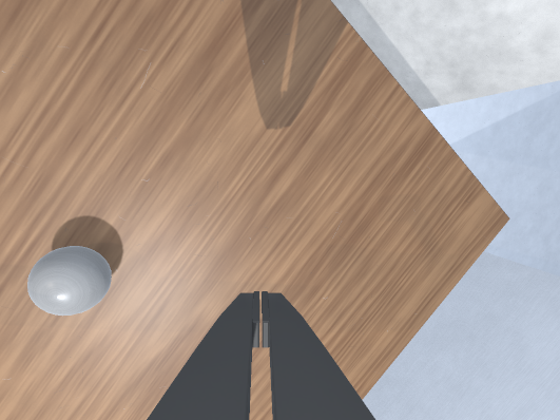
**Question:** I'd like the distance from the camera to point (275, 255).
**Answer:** 244 millimetres.

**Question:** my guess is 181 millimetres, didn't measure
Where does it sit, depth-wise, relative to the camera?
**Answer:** 244 millimetres.

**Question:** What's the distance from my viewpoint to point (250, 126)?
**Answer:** 216 millimetres.

